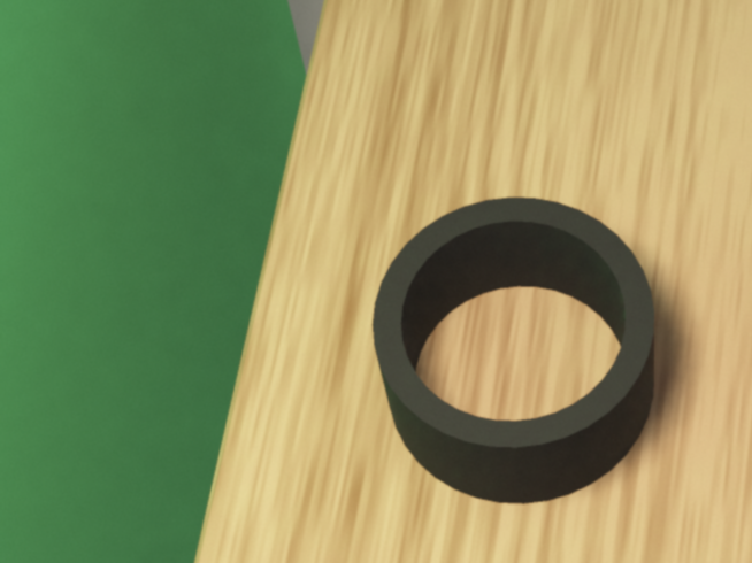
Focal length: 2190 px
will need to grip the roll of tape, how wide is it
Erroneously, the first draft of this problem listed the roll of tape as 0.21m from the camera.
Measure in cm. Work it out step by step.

Distance ≈ 73.4 cm
Edges: (375, 350), (653, 350)
Apparent size = 653 - 375 = 278 px
Real size = distance × apparent size / focal length = 73.4 × 278 / 2190 = 9.3 cm
